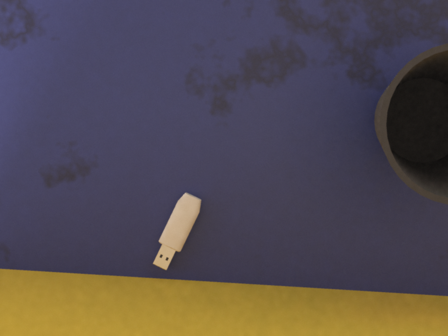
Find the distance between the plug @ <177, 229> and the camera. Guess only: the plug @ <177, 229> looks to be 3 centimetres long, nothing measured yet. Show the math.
Real span ≈ 4.2 cm
Edges: (159, 266), (193, 196)
Span in the image = sqrt((193 - 159)^2 + (266 - 196)^2) = 78 px
Focal length ≈ 1250 px
Depth = focal length * real span / span in the image = 1250 * 4.2 / 78 = 67.3 cm
